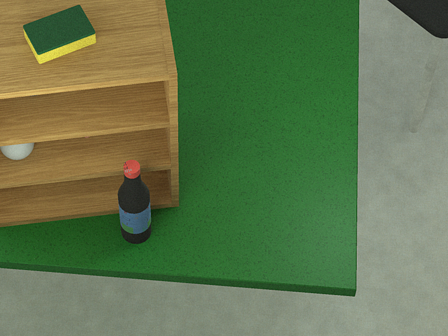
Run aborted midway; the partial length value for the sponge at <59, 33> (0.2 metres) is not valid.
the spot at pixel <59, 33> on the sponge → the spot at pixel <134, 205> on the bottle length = 0.4 metres
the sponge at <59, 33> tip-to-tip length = 0.1 metres
